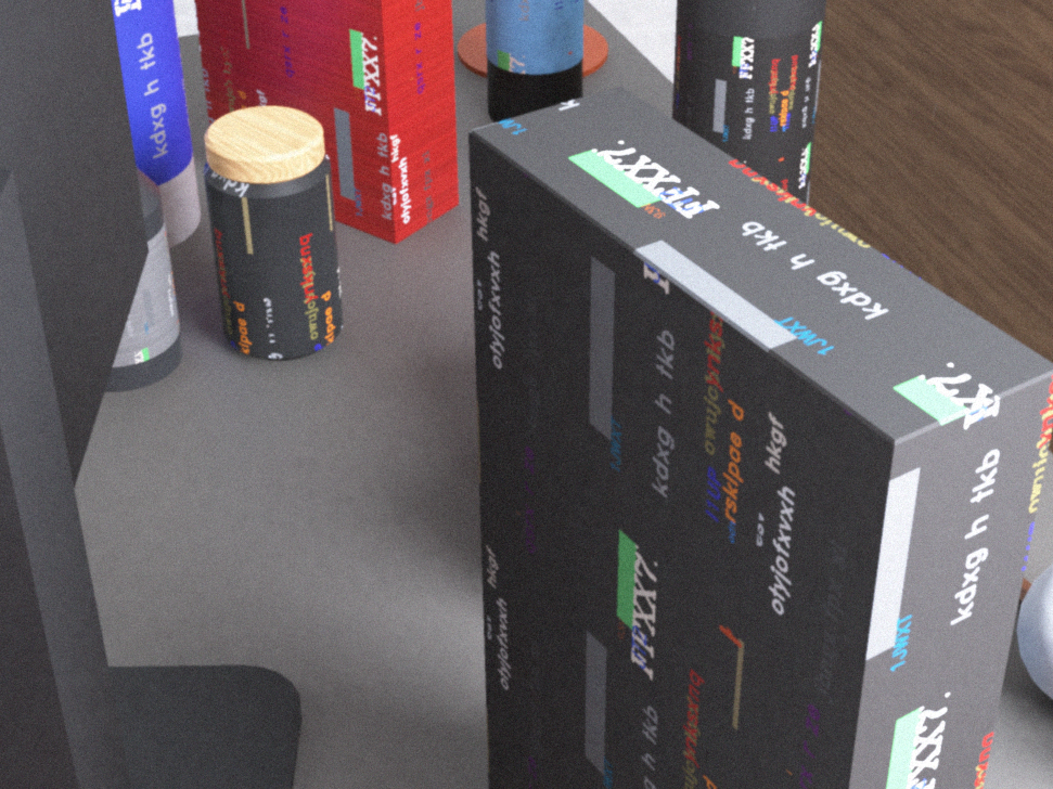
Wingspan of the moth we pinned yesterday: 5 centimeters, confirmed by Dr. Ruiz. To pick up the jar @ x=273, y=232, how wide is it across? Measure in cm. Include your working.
Depth ≈ 92.0 cm
Endpoints: (212, 240), (335, 226)
Apparent size = √((335 - 212)² + (240 - 226)²) = 124 px
Focal length ≈ 1870 px
Real size = depth · apparent size / focal length = 92.0 · 124 / 1870 = 6.1 cm
